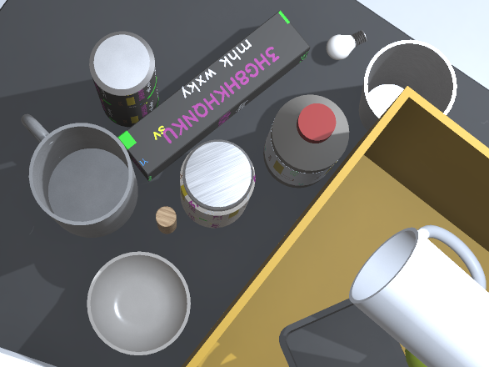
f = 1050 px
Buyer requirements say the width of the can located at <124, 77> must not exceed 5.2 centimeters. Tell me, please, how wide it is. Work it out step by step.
Distance from the camera ≈ 84.7 cm
Opposite edges: (96, 88), (155, 68)
Size in pixels = √((155 - 96)² + (88 - 68)²) = 62 px
Physical size = distance from the camera · size in pixels / focal length = 84.7 · 62 / 1050 = 5.0 cm
